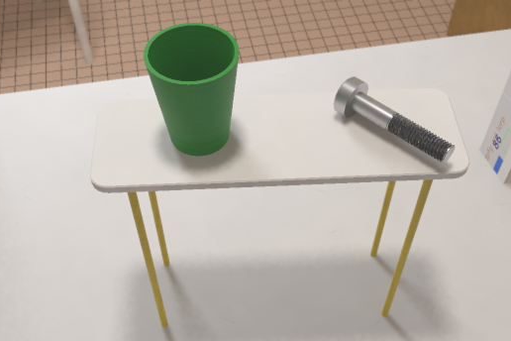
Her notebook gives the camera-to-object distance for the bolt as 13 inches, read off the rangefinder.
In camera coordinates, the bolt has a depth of 13 inches.
